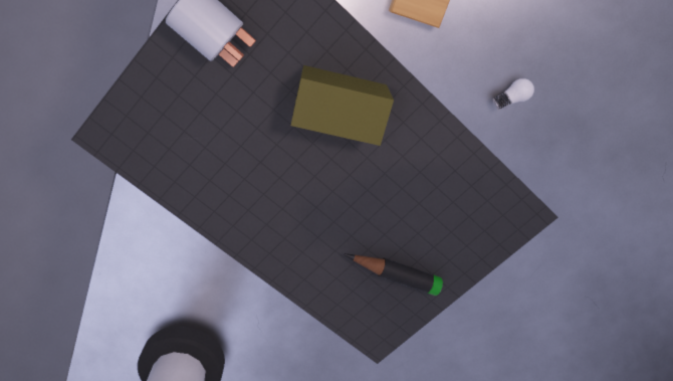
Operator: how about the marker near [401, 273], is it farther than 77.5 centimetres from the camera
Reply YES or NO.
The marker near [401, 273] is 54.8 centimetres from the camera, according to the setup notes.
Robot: NO
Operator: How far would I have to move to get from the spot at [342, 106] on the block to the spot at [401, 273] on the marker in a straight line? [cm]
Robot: 20.7 centimetres
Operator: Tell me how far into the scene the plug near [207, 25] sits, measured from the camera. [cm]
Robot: 40.9 centimetres
